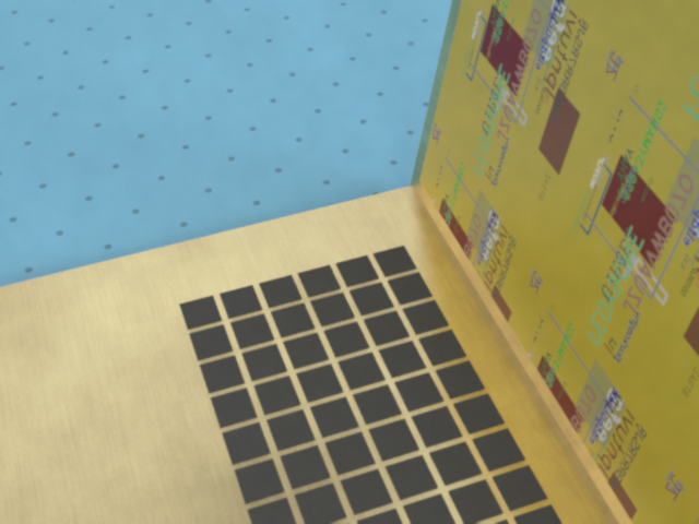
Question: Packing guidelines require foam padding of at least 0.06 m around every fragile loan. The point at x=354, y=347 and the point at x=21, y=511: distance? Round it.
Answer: 0.15 m.

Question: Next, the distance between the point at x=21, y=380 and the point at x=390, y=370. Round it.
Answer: 0.16 m.

